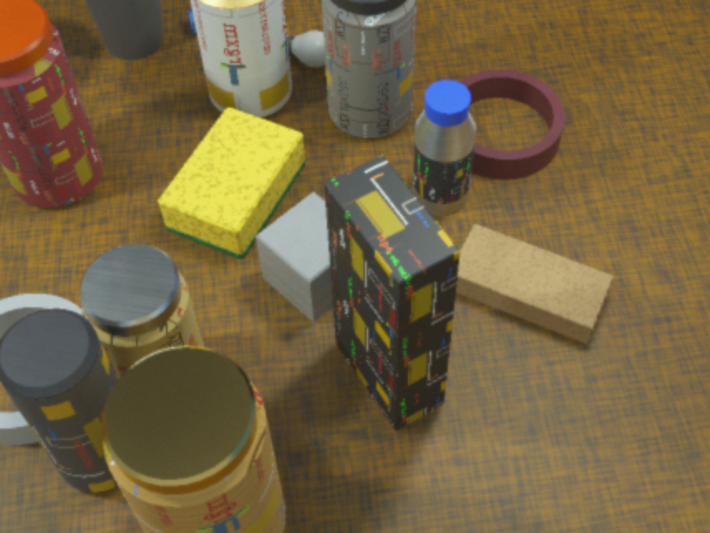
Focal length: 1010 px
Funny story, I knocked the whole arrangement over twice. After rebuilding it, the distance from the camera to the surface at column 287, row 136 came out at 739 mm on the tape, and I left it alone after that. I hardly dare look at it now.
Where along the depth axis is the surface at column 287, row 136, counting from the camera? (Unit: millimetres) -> 739 mm.
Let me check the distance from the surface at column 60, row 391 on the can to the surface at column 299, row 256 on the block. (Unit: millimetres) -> 191 mm.
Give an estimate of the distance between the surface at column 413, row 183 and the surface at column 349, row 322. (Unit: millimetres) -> 152 mm.
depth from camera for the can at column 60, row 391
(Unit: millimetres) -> 523 mm.
